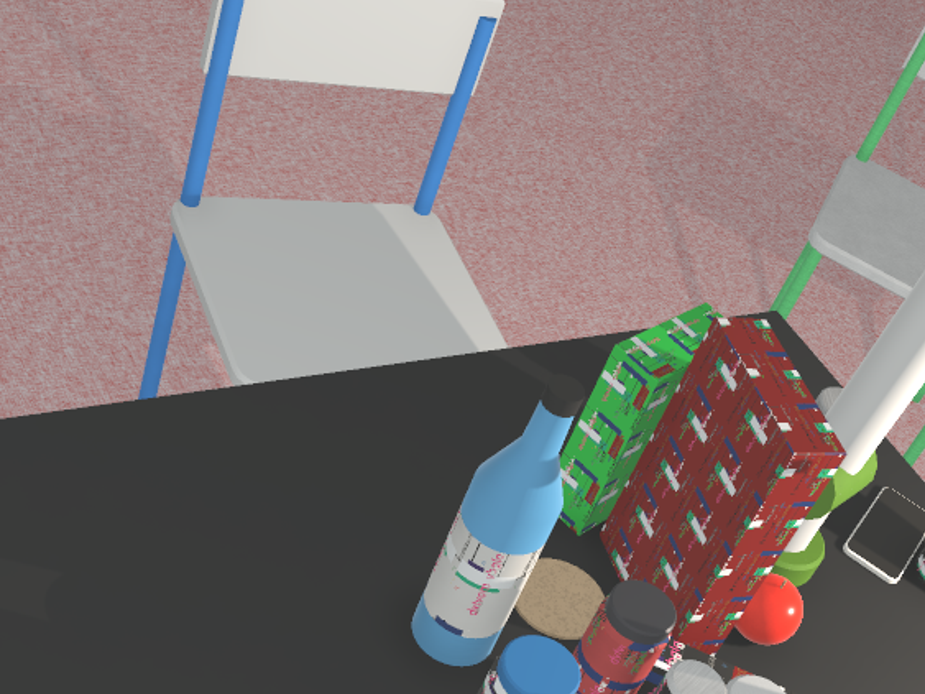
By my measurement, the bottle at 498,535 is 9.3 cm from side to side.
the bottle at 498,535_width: 9.3 cm
